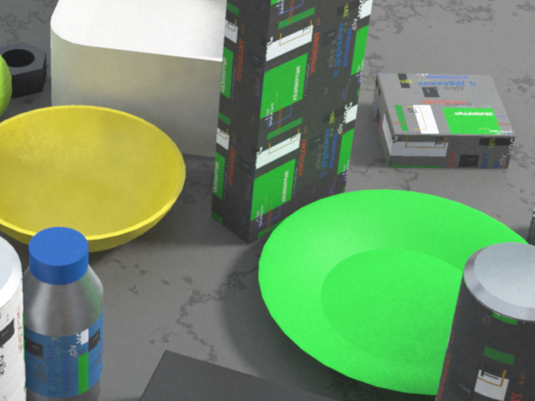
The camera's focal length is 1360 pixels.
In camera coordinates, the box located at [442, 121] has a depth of 35.8 inches.
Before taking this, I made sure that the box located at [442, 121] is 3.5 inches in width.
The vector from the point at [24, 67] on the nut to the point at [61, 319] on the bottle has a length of 12.4 inches.
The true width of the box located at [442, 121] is 3.5 inches.
